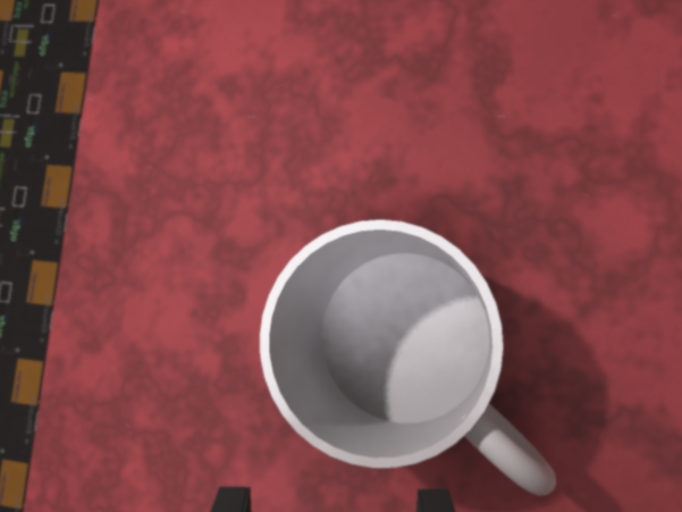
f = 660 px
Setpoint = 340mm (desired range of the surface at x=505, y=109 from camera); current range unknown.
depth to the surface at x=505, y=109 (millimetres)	295
